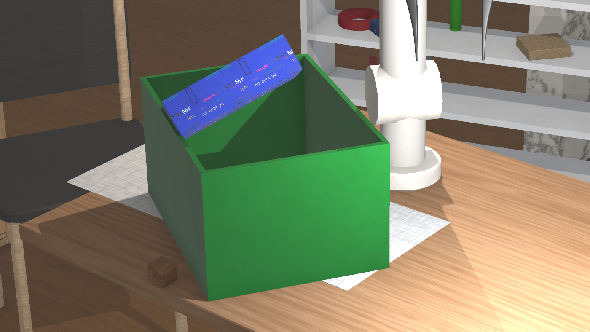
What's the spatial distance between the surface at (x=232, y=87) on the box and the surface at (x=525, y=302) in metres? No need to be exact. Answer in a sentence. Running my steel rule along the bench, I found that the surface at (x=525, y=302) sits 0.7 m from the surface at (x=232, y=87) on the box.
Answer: Taking depth into account, the surface at (x=232, y=87) on the box and the surface at (x=525, y=302) are 0.7 m apart.
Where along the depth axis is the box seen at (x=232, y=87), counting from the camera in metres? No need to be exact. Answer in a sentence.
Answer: The depth of the box seen at (x=232, y=87) is 3 m.
